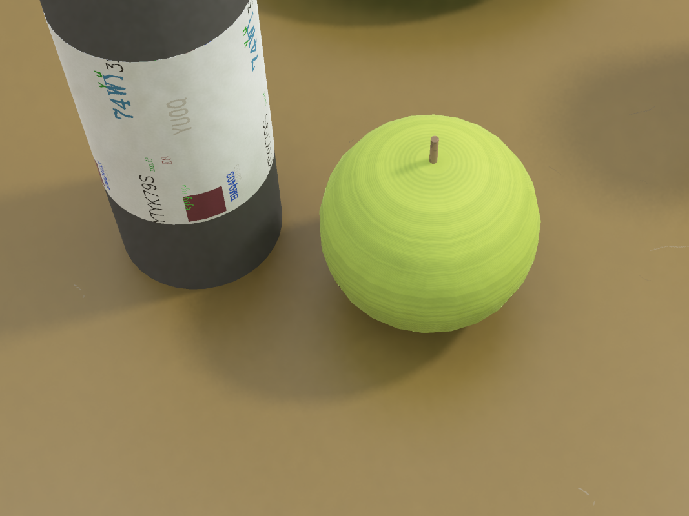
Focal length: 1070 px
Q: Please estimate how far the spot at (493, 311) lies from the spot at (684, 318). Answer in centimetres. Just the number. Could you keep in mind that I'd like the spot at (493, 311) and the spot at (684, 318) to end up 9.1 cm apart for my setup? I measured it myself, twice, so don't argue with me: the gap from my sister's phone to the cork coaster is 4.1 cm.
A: 7.3
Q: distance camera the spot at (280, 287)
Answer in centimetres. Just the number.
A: 38.1
